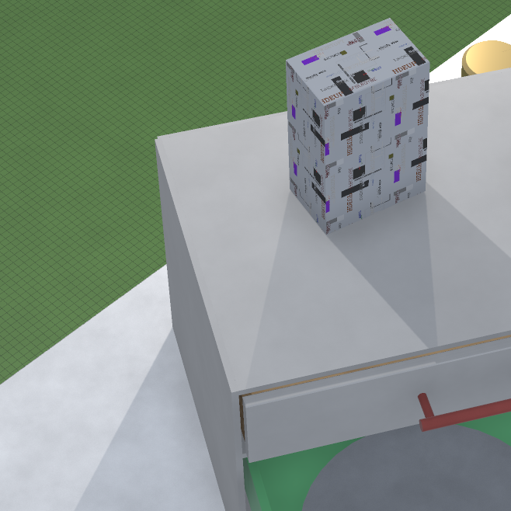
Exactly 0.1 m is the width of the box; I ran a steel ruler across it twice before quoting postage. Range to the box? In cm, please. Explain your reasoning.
True size ≈ 10.0 cm, as given
Opposite edges: (288, 128), (427, 124)
Apparent size = √((427 - 288)² + (128 - 124)²) = 139 px
Focal length ≈ 2170 px
Depth = focal length × true size / apparent size = 2170 × 10.0 / 139 = 156.1 cm
